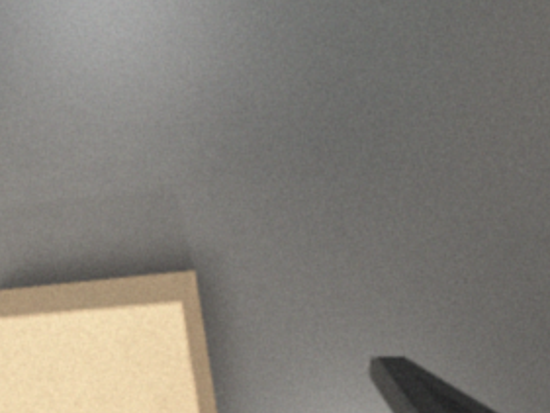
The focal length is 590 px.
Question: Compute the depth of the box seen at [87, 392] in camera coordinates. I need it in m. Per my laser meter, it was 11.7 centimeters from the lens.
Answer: 0.117 m

